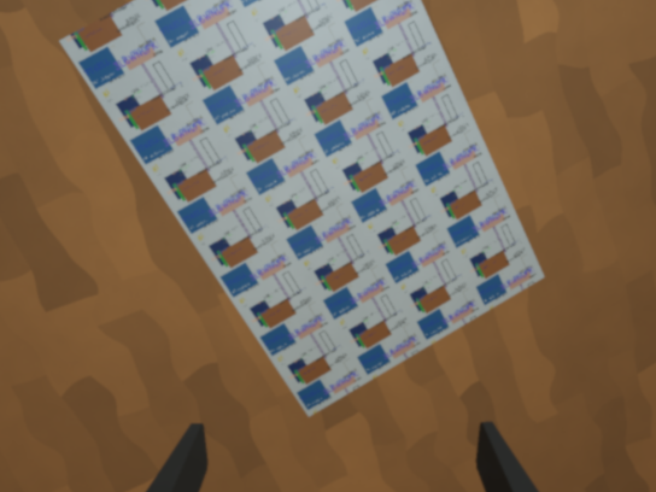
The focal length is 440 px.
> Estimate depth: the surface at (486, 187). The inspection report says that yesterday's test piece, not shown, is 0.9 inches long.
About 12.3 inches.
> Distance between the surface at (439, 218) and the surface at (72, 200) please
About 9.6 inches.
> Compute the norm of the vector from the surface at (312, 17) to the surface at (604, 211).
About 10.1 inches.
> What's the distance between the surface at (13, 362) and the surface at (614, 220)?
About 17.4 inches.
